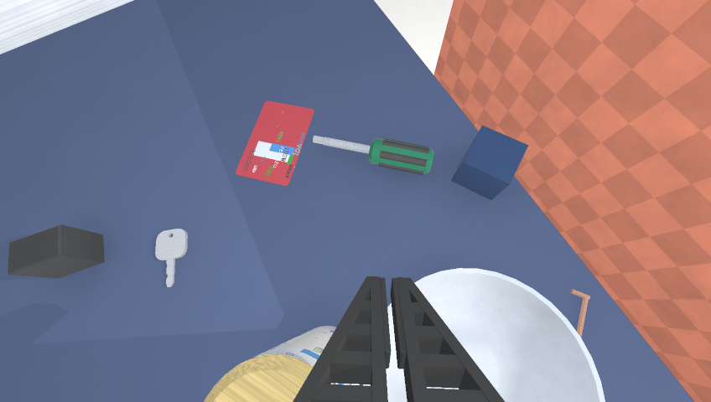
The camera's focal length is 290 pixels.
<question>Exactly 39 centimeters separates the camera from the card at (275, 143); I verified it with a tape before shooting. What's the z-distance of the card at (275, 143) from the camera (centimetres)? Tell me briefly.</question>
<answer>The distance from the camera to the card at (275, 143) is 39 centimeters.</answer>
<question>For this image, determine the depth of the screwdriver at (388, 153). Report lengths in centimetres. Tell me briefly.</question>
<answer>The screwdriver at (388, 153) has a depth from the camera of 34 centimeters.</answer>
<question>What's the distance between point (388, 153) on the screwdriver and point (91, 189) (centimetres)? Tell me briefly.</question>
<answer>Between point (388, 153) on the screwdriver and point (91, 189), the distance is 39.5 centimeters.</answer>
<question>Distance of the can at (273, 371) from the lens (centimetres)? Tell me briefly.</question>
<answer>In camera coordinates, the can at (273, 371) has a depth of 13.6 centimeters.</answer>
